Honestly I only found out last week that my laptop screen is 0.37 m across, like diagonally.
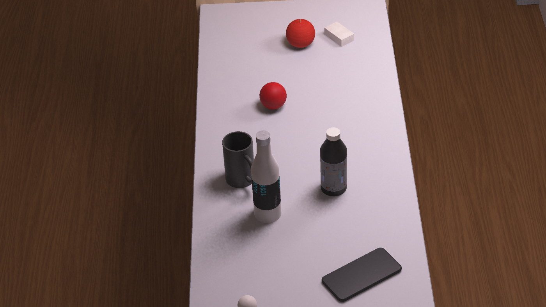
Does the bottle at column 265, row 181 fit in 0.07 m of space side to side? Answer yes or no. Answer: Yes.
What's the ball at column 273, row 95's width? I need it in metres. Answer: 0.06
